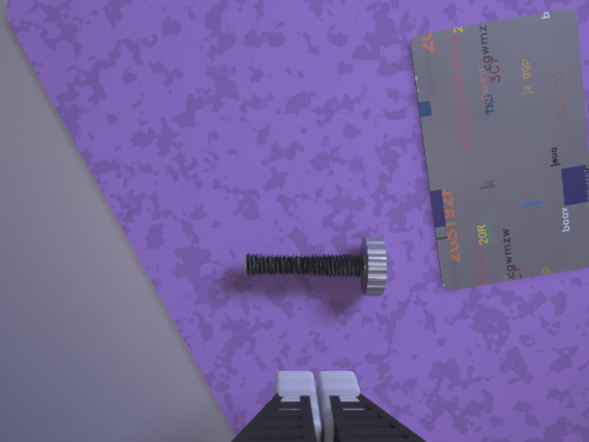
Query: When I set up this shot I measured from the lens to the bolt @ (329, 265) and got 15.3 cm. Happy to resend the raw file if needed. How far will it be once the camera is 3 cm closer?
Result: 12.3 cm.
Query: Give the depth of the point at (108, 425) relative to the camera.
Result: Approx. 17.5 cm.
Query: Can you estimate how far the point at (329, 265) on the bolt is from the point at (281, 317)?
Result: Approx. 3 cm.
